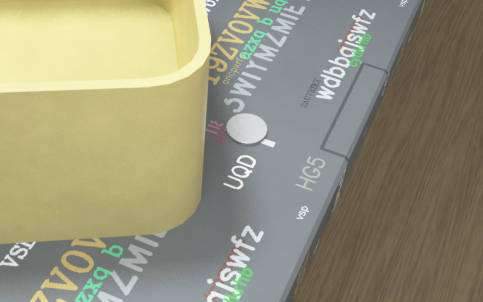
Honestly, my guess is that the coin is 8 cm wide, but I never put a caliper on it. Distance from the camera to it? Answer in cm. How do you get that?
Actual size ≈ 1.9 cm
Edge pixels: (226, 129), (267, 129)
Apparent size = 267 - 226 = 41 px
Focal length ≈ 810 px
Distance = focal length · actual size / apparent size = 810 · 1.9 / 41 = 37.5 cm
